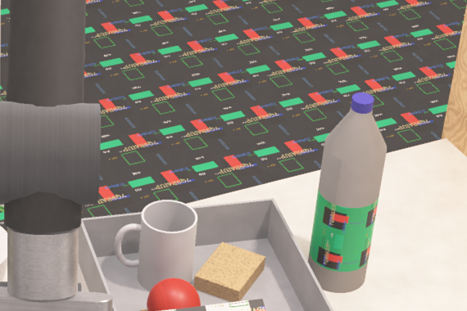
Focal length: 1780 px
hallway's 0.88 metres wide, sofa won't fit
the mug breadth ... 0.12 metres
